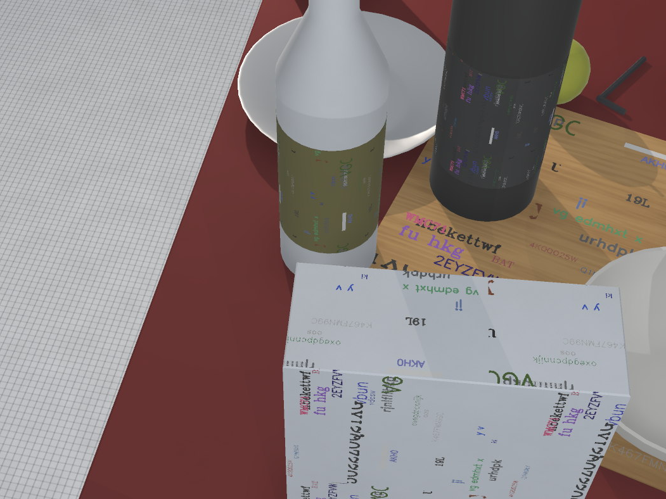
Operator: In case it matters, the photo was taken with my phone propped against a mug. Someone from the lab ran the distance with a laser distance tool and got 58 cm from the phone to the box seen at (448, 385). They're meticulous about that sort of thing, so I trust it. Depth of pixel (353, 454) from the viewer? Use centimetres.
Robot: 65.1
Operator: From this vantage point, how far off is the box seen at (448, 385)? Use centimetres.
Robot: 58
